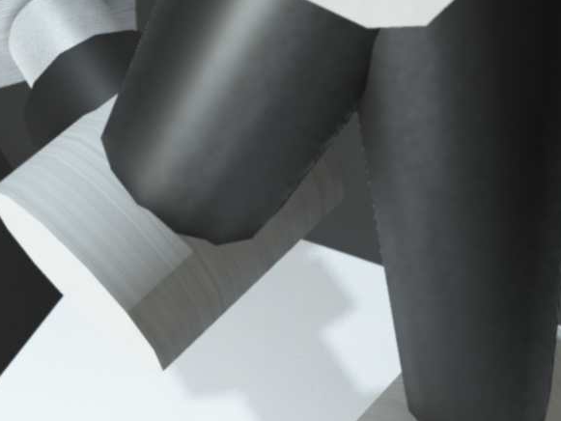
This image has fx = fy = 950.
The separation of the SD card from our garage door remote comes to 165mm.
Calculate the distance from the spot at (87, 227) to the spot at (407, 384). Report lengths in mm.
195mm
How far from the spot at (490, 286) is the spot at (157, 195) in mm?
130mm
